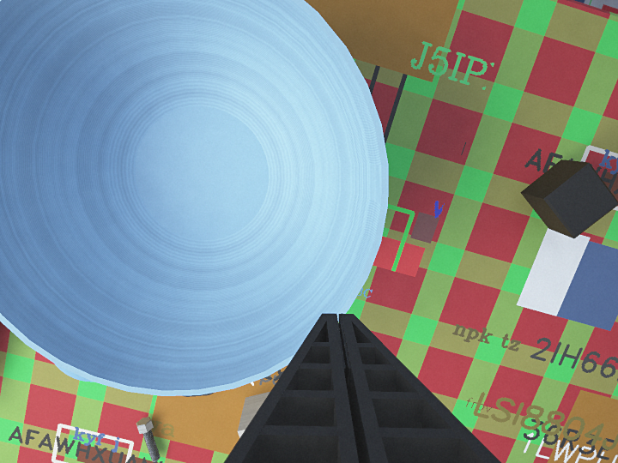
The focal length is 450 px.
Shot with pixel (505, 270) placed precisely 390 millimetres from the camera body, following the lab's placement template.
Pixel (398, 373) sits 151 millimetres from the camera.
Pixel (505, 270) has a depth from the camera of 390 millimetres.
